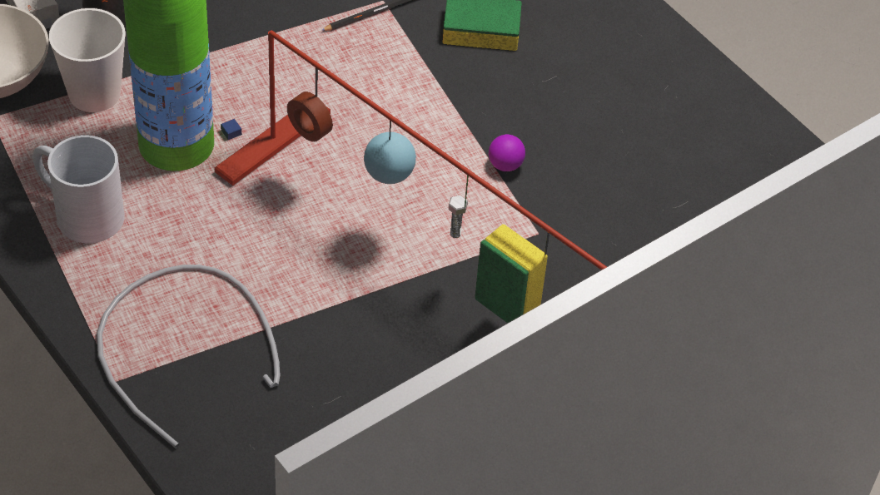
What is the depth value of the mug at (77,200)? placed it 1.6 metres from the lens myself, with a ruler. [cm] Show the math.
Depth = 160.0 cm (from the question)
Answer: 160.0 cm
